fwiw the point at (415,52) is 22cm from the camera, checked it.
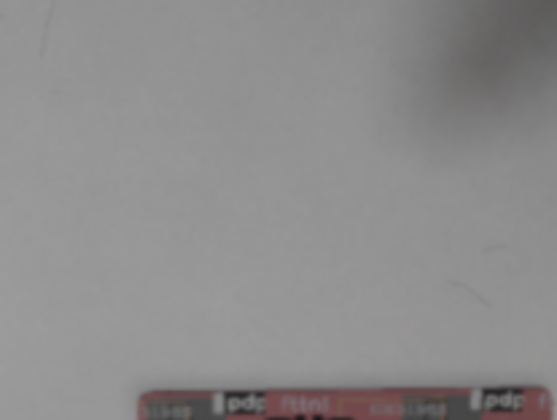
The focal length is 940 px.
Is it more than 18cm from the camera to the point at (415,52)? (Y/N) Y
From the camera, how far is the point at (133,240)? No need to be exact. approximately 24cm
